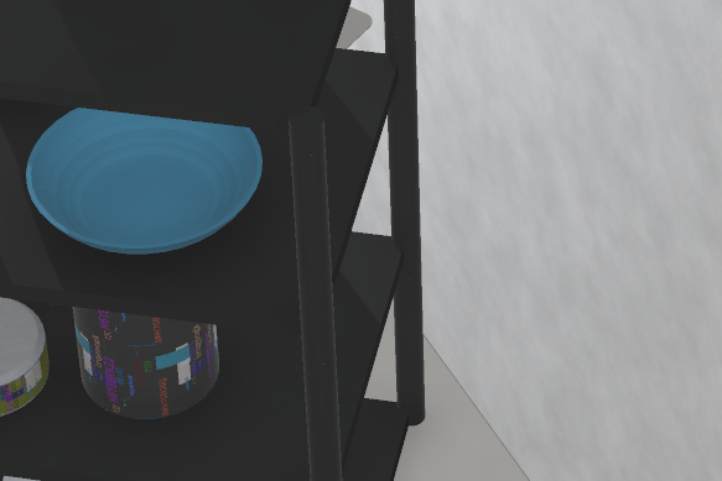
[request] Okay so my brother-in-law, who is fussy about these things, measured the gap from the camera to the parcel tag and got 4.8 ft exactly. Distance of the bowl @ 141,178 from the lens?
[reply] roughly 6.8 ft
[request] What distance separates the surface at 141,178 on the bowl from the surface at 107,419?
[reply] roughly 0.6 ft
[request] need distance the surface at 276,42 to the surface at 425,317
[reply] roughly 5 ft
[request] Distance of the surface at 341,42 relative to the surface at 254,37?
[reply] roughly 2.5 ft
